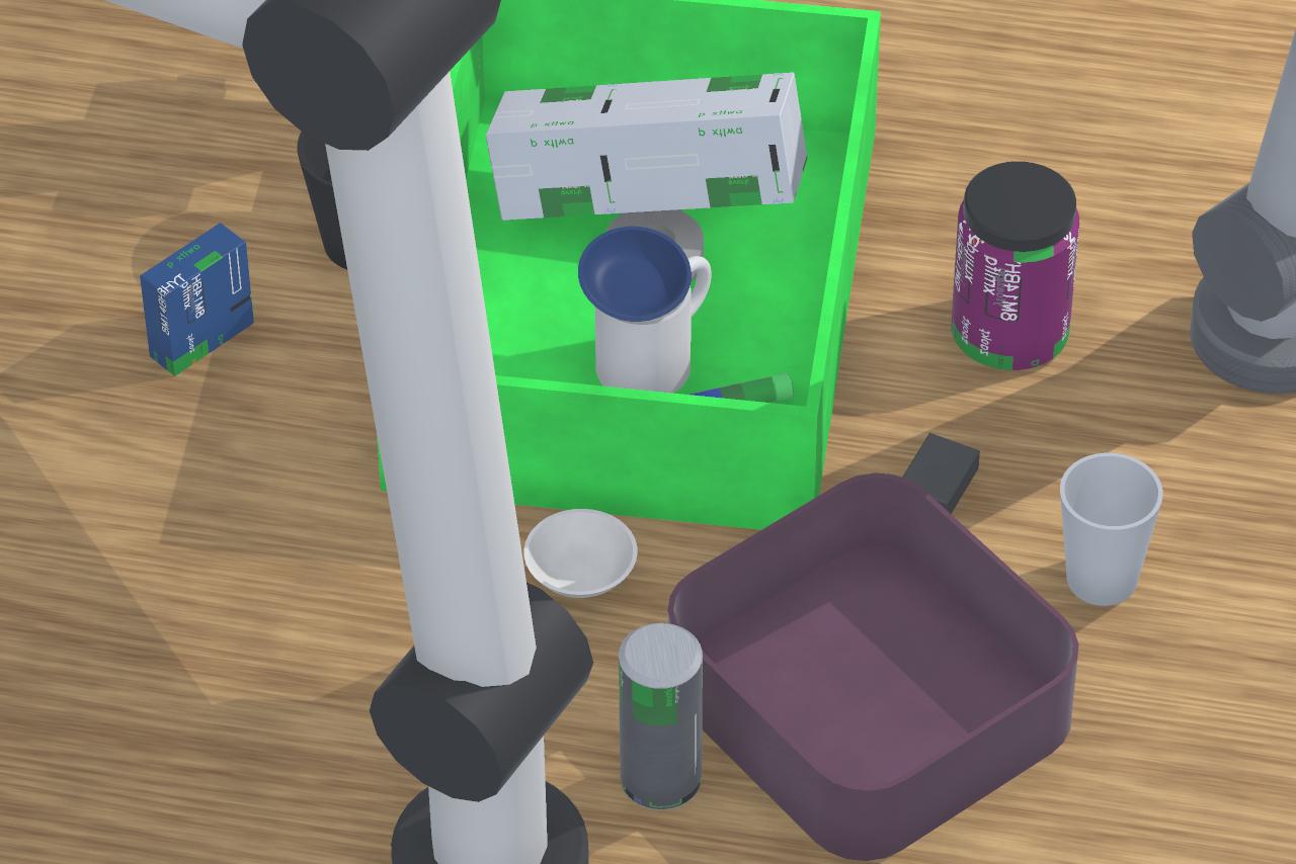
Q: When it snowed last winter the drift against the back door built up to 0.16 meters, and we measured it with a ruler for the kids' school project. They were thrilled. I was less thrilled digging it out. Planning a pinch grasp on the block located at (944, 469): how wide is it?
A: 0.04 meters
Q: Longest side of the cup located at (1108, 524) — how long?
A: 0.1 meters
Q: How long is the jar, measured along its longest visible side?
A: 0.15 meters
